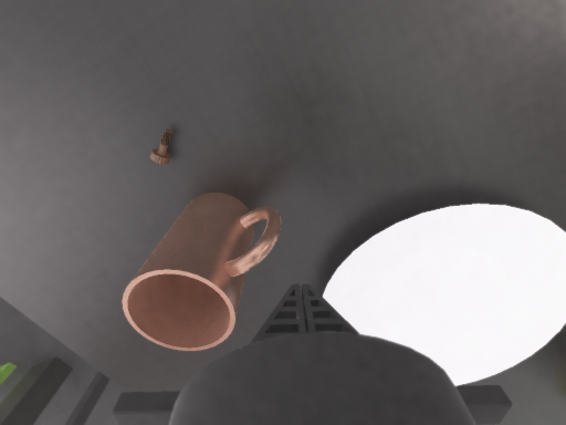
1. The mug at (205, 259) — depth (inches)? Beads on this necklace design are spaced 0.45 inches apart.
I'd say 6.6 inches.
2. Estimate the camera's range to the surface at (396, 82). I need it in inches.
Depth: 8 inches.
